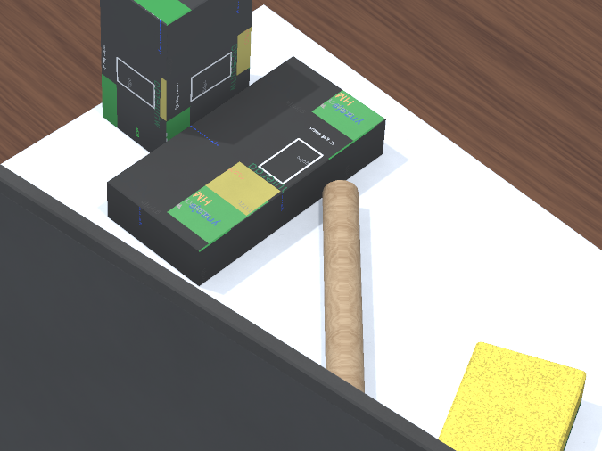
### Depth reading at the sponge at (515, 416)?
1.61 m

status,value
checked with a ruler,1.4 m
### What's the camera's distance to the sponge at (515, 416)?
1.4 m

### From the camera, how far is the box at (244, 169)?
1.52 m

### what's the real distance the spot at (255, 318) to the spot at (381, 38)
1.16 m

